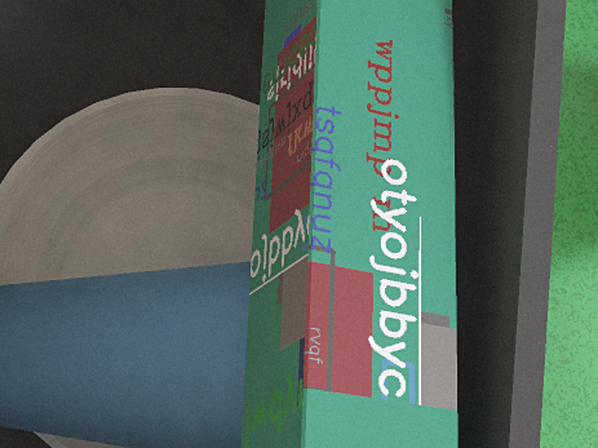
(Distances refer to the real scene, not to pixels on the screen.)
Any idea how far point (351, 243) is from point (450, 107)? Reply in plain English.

~58 mm

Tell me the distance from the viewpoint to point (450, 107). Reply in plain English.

Somewhere near 378 mm.

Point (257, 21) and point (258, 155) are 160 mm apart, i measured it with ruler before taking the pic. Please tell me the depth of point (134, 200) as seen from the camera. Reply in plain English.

519 mm from the camera.

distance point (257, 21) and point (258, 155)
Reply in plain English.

It comes to 160 mm.

